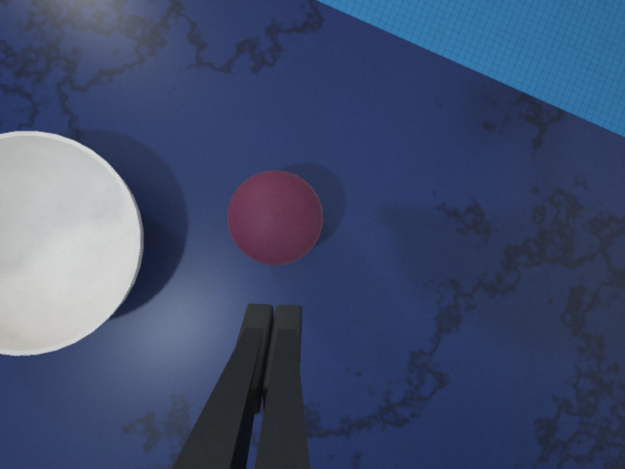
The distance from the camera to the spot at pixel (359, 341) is 26 cm.
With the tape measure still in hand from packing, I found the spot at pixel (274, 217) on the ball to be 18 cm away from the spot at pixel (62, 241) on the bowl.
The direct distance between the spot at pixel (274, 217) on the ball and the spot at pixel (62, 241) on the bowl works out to 18 cm.
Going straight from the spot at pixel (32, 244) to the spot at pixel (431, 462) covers 35.8 cm.
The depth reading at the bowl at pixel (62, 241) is 24.7 cm.
